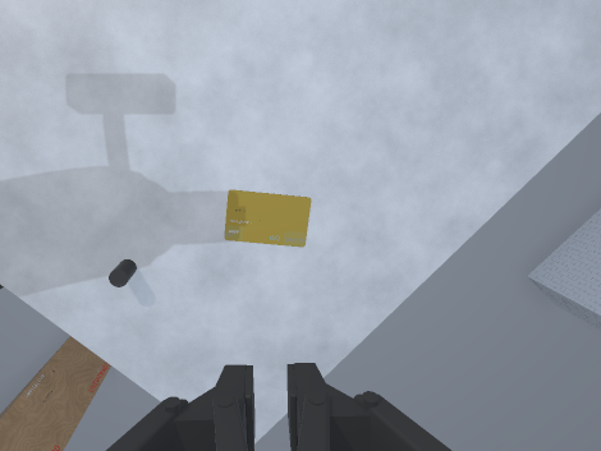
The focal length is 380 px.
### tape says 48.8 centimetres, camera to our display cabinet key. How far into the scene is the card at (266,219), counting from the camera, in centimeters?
39 centimetres

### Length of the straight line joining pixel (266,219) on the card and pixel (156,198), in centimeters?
11.4 centimetres

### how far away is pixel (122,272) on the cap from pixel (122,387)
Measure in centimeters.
135.5 centimetres

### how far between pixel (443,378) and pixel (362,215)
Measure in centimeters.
146.8 centimetres

